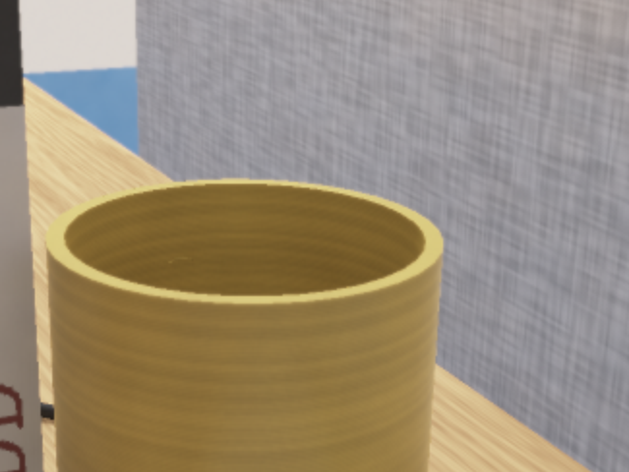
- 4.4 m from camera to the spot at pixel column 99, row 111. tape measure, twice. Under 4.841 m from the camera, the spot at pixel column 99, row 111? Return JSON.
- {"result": true}
